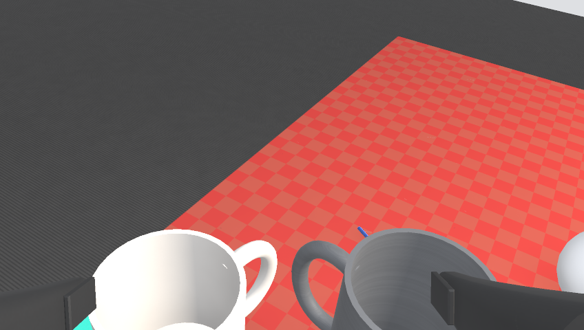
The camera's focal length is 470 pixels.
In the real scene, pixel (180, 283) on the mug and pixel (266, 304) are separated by 2.8 inches, point to point.
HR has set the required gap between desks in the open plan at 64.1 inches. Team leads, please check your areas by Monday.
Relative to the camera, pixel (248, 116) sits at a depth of 88.7 inches.
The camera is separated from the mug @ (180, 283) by 10.9 inches.
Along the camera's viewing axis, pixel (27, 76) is 93.7 inches out.
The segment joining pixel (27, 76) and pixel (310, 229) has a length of 97 inches.
